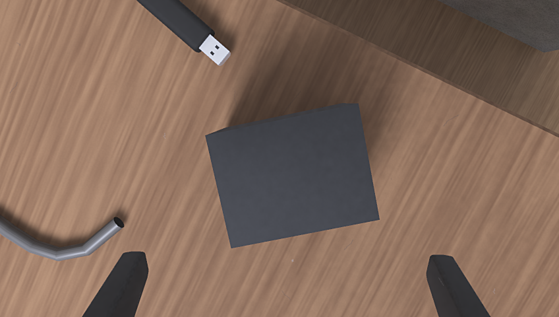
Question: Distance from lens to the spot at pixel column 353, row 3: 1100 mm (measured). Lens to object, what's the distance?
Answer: 1100 mm.

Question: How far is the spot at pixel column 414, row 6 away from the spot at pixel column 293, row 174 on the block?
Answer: 1071 mm.

